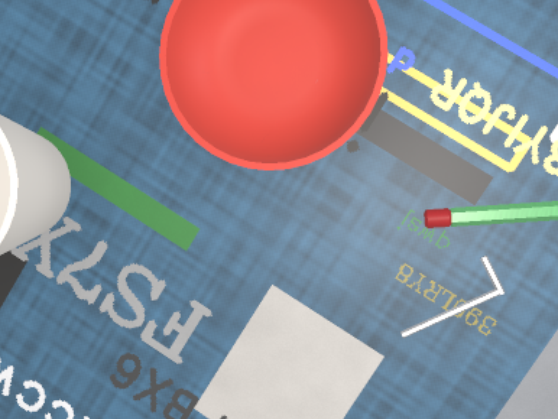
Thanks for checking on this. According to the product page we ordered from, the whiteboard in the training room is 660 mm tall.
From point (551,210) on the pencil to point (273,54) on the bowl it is 139 mm.
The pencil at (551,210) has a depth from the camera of 334 mm.
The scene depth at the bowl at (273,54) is 349 mm.
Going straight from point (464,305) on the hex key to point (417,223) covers 42 mm.
